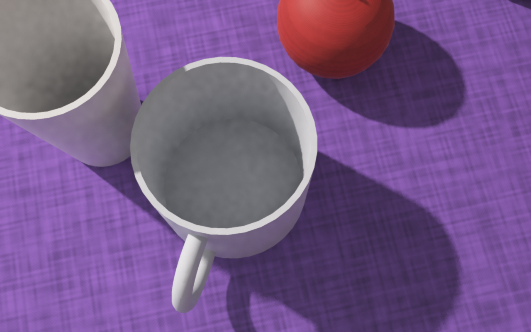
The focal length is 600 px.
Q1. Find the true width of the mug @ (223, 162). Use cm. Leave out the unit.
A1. 8.3

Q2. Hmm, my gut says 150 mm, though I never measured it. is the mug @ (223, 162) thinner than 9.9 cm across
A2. Yes

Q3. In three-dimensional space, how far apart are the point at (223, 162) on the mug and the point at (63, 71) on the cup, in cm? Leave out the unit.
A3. 10.9

